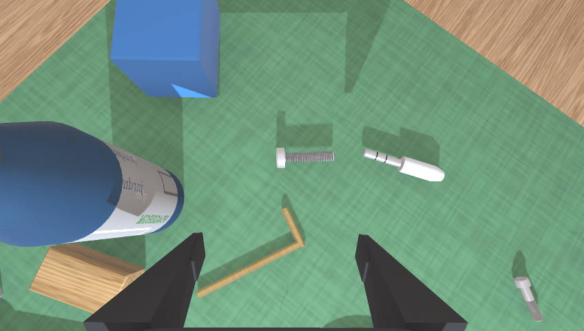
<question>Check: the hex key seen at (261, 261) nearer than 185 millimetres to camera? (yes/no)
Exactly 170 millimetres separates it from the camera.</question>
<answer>Yes.</answer>
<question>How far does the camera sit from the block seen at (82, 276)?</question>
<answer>147 millimetres.</answer>
